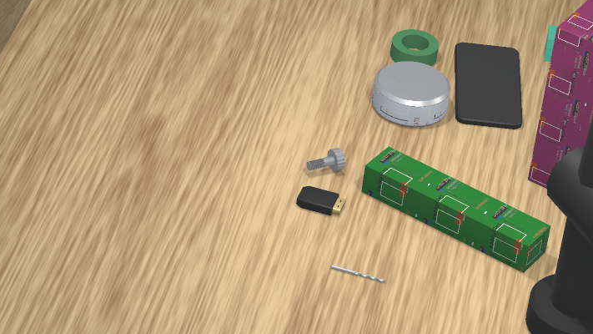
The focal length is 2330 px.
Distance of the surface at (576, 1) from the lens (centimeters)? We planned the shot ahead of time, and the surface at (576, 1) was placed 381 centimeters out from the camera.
I'll go with the given 381 centimeters.
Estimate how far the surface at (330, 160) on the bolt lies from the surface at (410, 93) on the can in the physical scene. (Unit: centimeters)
I get 19 centimeters.
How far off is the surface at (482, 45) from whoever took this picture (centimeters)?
Depth: 366 centimeters.
